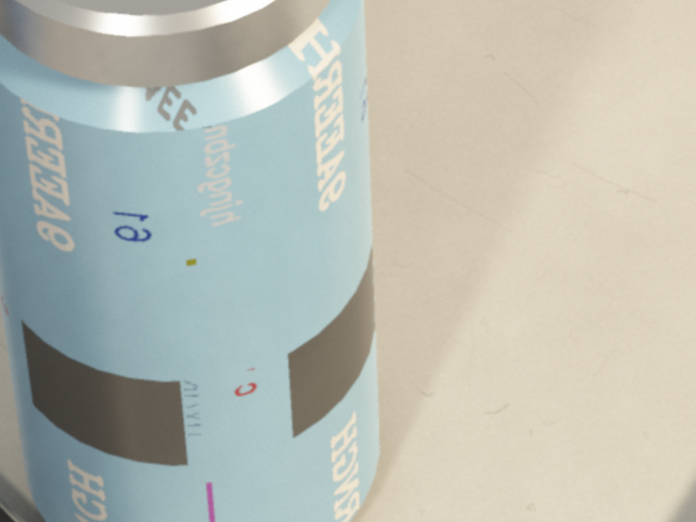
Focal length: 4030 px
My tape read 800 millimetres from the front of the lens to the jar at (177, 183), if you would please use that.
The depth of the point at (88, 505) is 890 millimetres.
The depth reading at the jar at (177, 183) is 800 millimetres.
